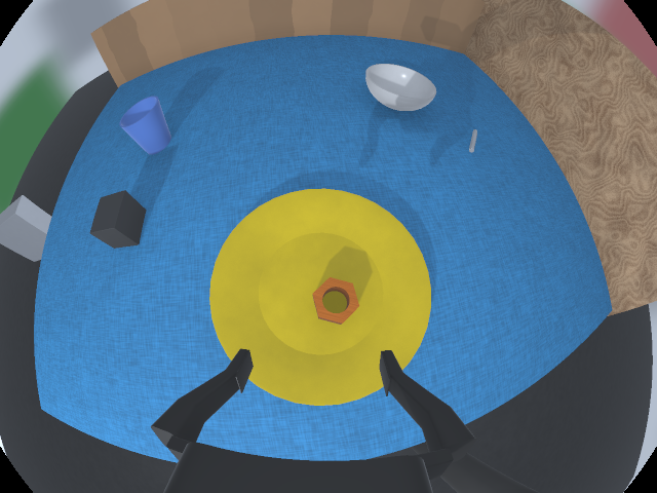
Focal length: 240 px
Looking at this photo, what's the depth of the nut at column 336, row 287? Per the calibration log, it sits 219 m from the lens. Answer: It looks closer to 219 millimeters, so I'd double-check that 219 m.
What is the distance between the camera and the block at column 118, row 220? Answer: 205 millimeters
